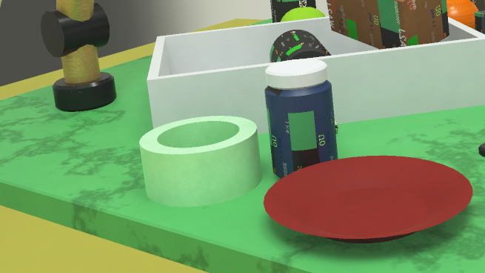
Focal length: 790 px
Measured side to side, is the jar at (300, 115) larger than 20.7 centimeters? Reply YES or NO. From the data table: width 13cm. NO
